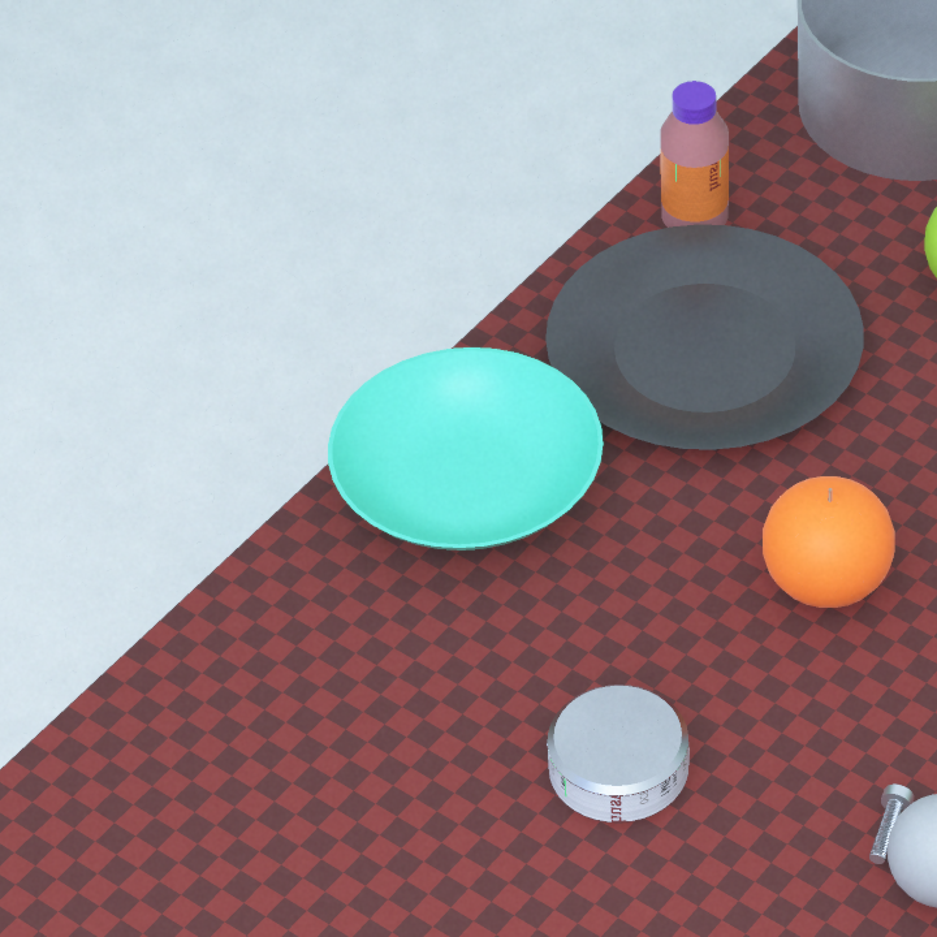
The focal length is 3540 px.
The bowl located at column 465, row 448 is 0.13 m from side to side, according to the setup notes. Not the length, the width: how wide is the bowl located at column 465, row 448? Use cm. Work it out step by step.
Actual size = 13.0 cm, as given
Answer: 13.0 cm
